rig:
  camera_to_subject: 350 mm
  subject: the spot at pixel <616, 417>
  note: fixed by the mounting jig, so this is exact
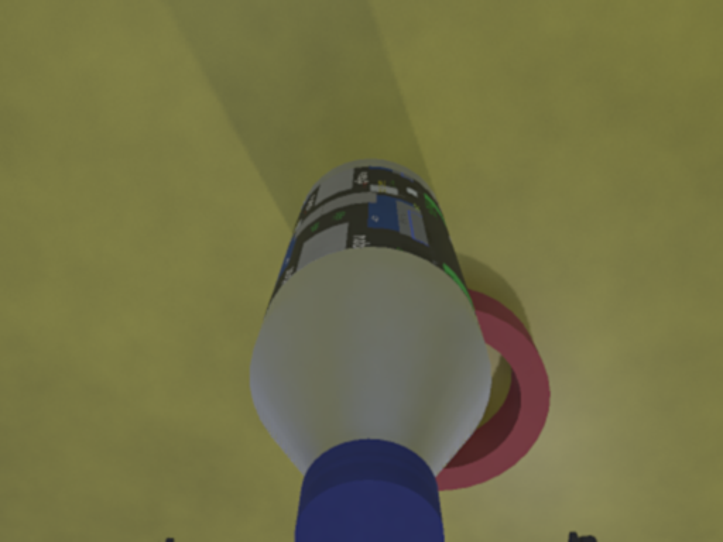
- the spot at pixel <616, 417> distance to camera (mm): 350
